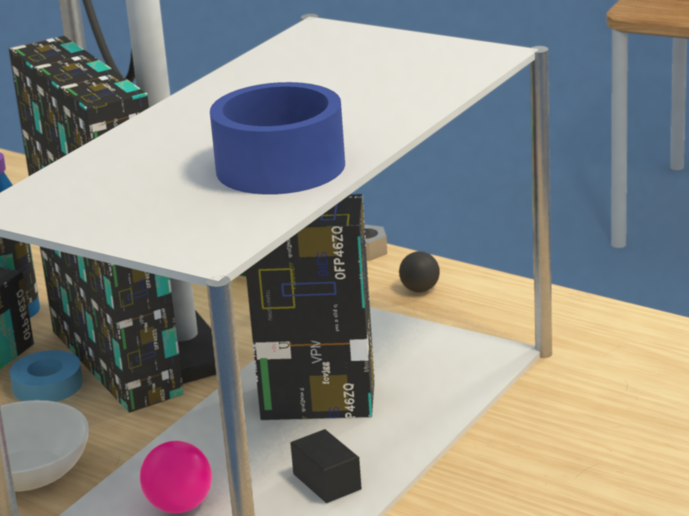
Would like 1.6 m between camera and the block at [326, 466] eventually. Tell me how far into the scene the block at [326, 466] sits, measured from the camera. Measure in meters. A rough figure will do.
1.4 m
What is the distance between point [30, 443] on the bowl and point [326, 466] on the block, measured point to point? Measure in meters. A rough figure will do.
0.3 m
